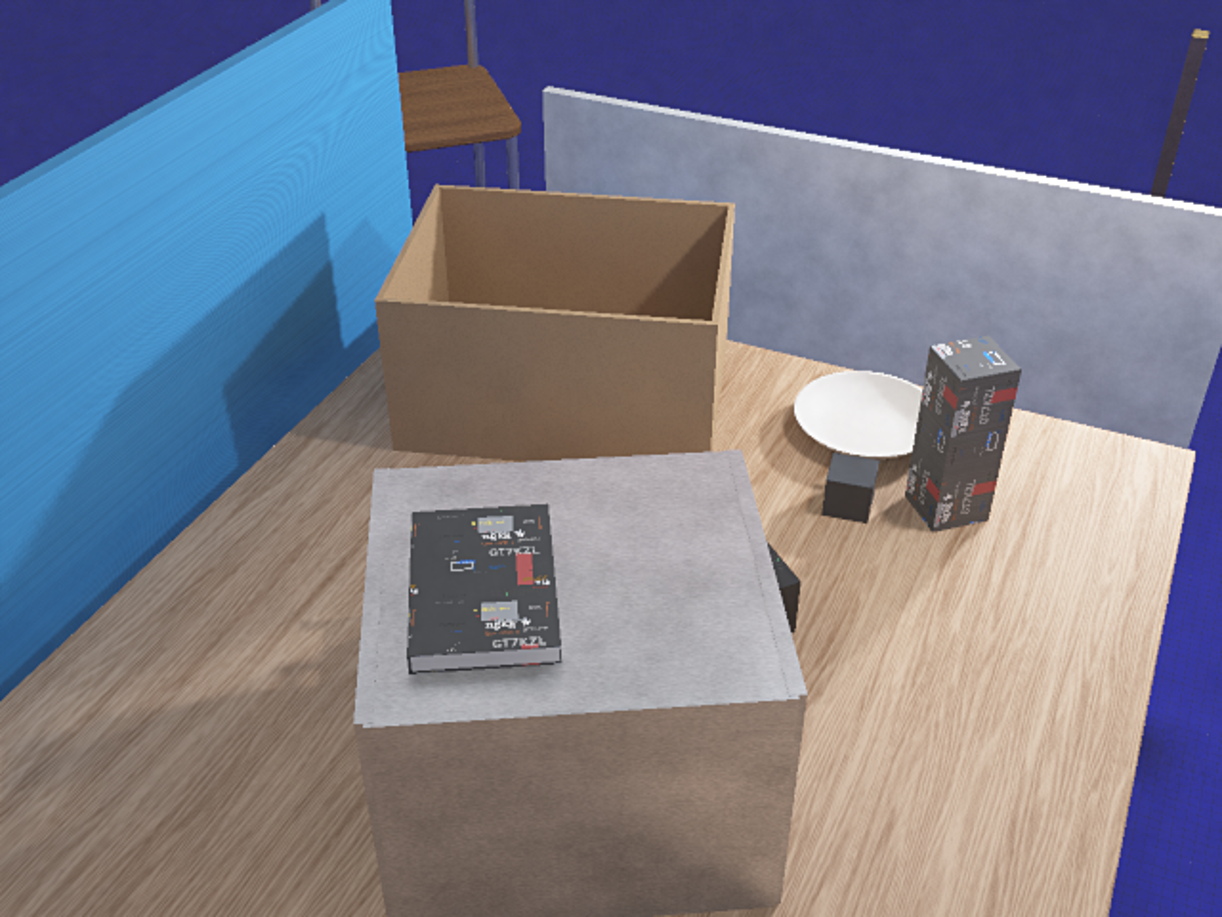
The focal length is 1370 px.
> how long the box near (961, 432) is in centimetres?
23 cm.
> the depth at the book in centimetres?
111 cm.
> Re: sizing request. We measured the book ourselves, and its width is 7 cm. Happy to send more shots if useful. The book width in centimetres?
7 cm.
